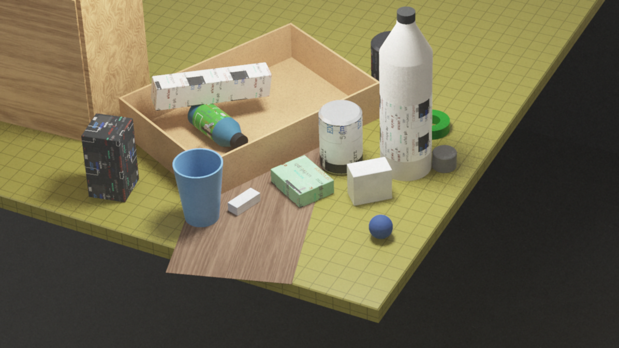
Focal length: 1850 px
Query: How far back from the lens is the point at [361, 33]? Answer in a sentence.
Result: The distance between the lens and the point at [361, 33] is 3.52m.
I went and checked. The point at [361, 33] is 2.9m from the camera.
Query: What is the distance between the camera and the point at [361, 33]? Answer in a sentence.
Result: The camera sees the point at [361, 33] at a depth of 2.9m.
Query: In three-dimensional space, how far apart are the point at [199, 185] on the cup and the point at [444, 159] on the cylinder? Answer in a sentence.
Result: The segment joining the point at [199, 185] on the cup and the point at [444, 159] on the cylinder has a length of 0.36m.
